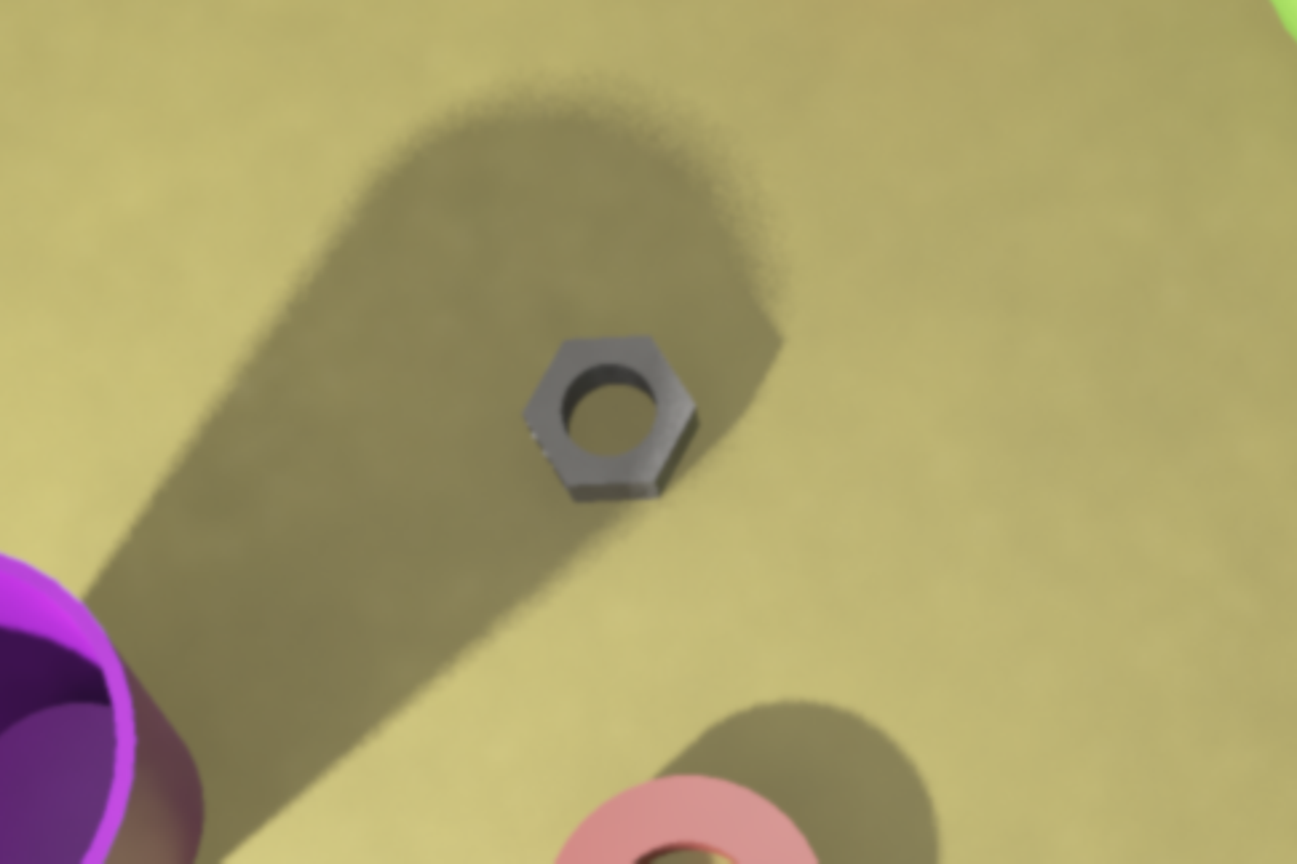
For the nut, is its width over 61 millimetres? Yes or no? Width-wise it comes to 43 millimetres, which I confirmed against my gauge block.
no

